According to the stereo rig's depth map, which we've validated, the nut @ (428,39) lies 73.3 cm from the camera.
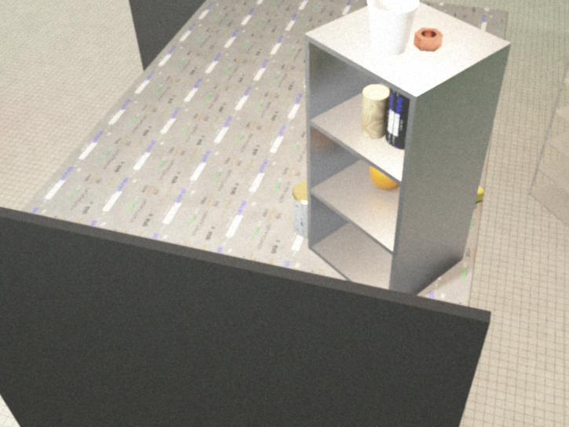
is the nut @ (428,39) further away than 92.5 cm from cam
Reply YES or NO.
NO
